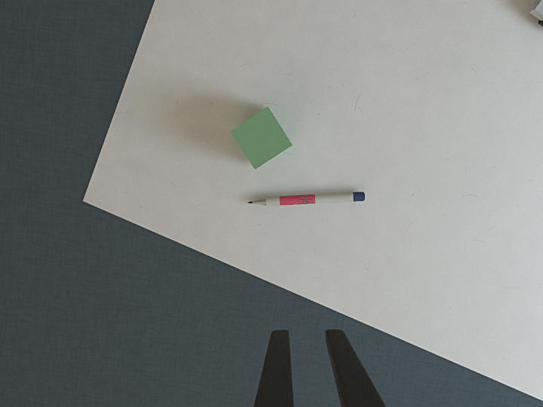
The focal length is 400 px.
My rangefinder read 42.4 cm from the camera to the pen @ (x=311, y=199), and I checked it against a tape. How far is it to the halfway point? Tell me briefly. Going by the figure you gave, it's 21.2 cm.
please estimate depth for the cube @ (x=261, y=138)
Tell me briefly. 38.1 cm from the camera.
